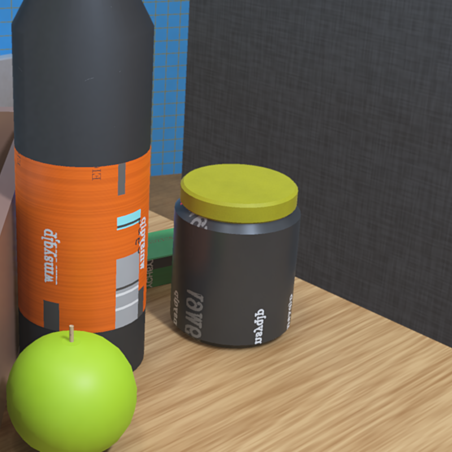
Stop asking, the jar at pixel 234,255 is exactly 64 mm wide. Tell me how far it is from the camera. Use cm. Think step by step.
Real span = 6.4 cm (from the question)
Opposite edges: (173, 250), (296, 261)
Apparent span = √((296 - 173)² + (261 - 250)²) = 123 px
Focal length ≈ 1010 px
Distance = focal length × real span / apparent span = 1010 × 6.4 / 123 = 52.6 cm
